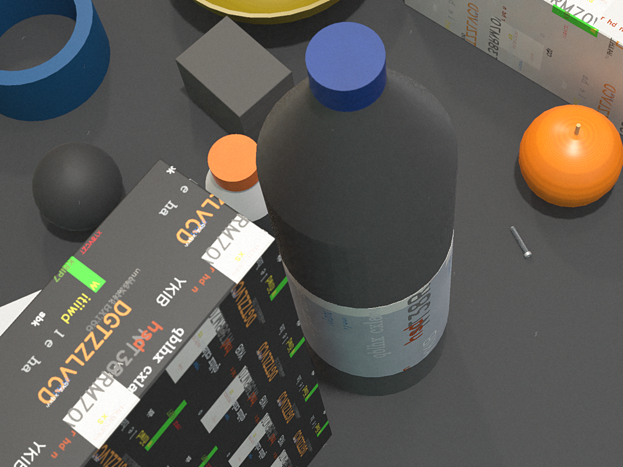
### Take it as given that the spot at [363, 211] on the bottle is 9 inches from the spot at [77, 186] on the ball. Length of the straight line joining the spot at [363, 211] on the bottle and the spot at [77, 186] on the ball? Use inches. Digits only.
9

